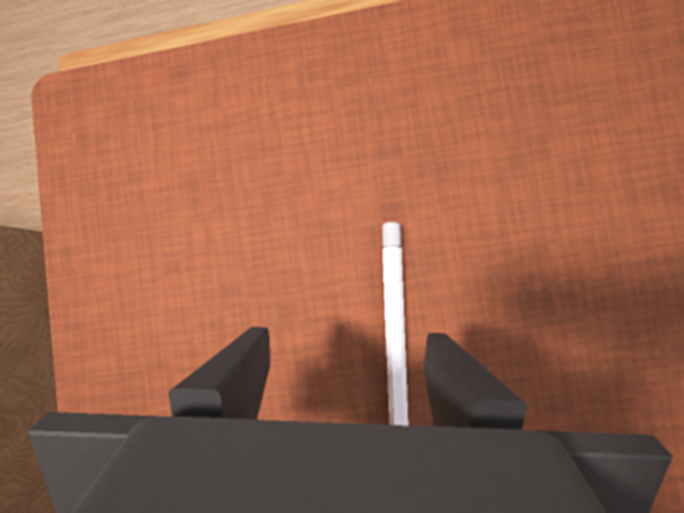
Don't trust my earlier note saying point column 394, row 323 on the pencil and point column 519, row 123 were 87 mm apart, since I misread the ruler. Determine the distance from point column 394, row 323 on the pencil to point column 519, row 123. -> 107 mm
